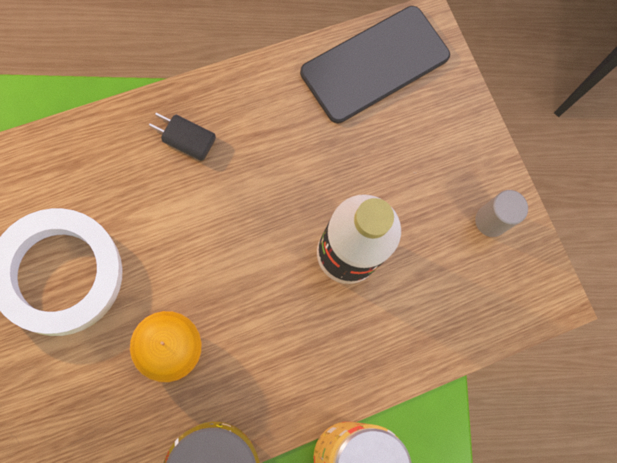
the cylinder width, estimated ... 3.2 cm
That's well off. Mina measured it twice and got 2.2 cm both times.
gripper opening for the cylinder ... 2.2 cm
